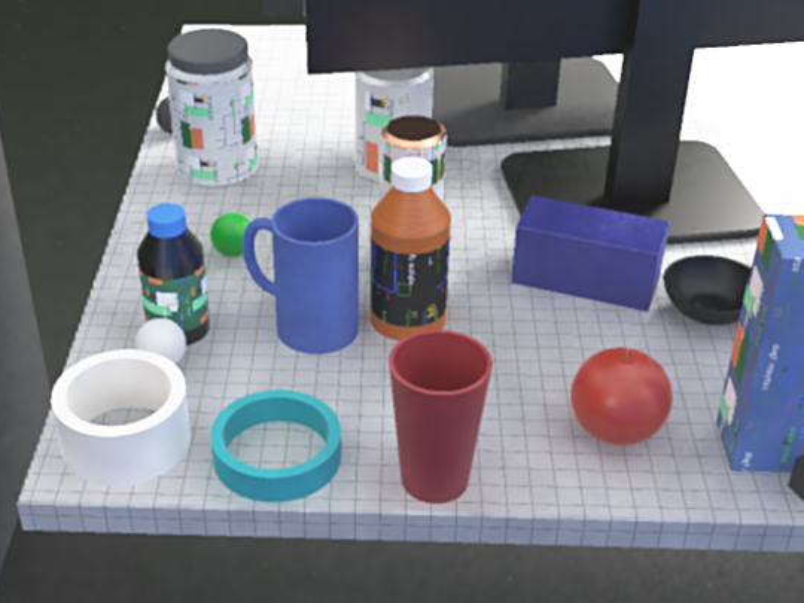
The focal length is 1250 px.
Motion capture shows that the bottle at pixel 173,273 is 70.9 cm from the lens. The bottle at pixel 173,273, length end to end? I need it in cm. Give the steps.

Depth = 70.9 cm (your figure)
Endpoints: (165, 203), (177, 325)
Size in pixels = sqrt((177 - 165)^2 + (325 - 203)^2) = 123 px
Real size = depth * size in pixels / focal length = 70.9 * 123 / 1250 = 7.0 cm
